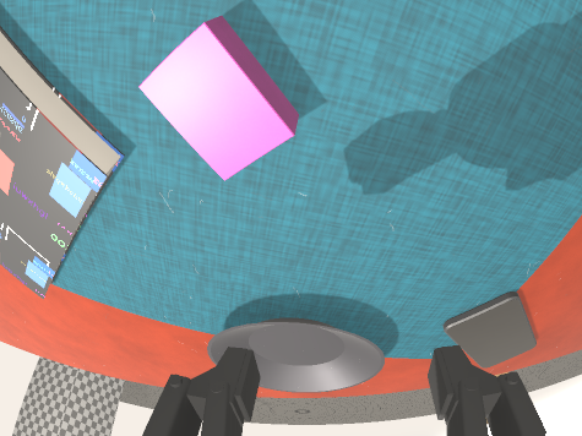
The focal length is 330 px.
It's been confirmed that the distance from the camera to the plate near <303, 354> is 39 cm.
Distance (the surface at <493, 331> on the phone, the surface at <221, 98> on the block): 38.7 cm
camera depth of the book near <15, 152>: 19.7 cm
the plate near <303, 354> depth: 39 cm
